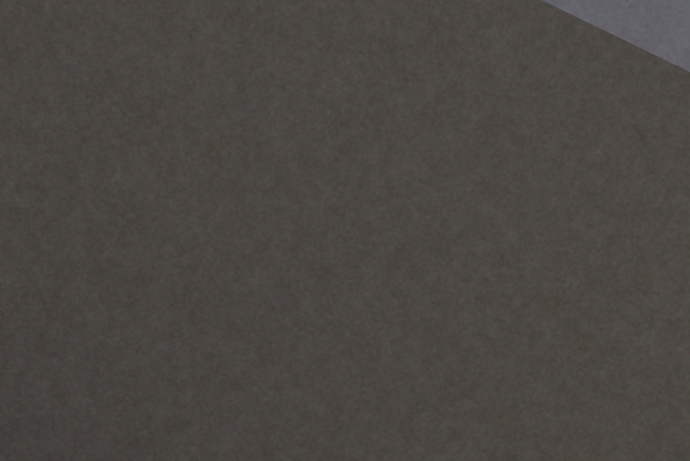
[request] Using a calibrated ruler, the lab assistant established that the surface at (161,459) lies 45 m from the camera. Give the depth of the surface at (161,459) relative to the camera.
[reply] About 45.2 cm, going by the photo. Is 45 m a typo?
